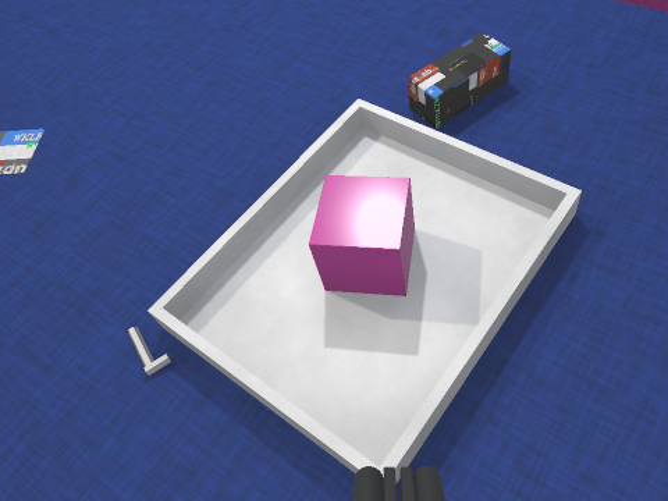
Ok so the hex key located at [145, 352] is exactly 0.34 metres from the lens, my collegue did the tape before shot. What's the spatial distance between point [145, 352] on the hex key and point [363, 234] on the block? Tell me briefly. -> It comes to 0.145 metres.
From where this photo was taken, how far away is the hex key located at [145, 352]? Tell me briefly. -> You said it's 0.34 metres.
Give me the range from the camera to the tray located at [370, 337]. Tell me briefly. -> Depth: 0.323 metres.
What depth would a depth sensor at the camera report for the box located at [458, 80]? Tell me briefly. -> The camera is 0.391 metres from the box located at [458, 80].
